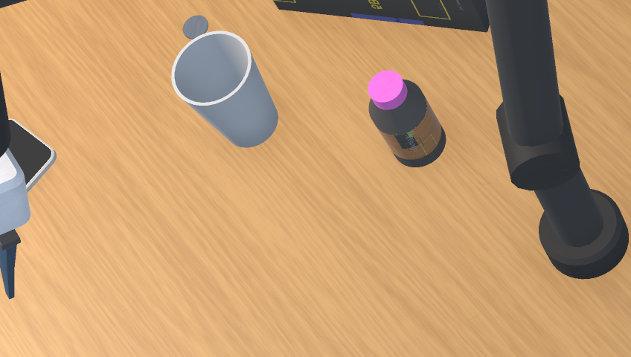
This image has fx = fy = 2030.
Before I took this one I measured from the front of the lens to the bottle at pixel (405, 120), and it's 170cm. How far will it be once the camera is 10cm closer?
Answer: 160cm
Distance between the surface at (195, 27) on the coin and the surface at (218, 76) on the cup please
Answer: 11cm
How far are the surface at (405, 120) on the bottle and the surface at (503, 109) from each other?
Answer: 19cm
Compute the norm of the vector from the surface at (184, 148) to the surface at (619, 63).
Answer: 40cm
